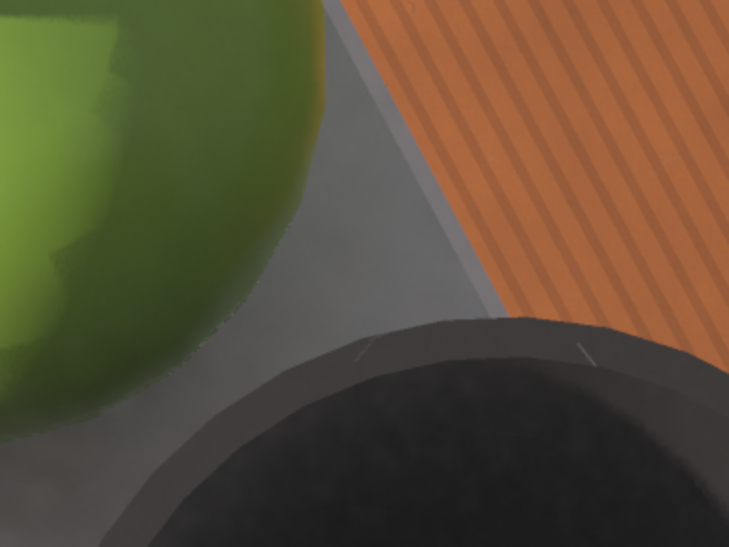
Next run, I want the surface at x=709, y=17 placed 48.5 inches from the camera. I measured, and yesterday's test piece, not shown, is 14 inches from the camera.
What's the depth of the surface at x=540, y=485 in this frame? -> 13.6 inches
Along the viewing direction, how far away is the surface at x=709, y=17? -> 49.9 inches
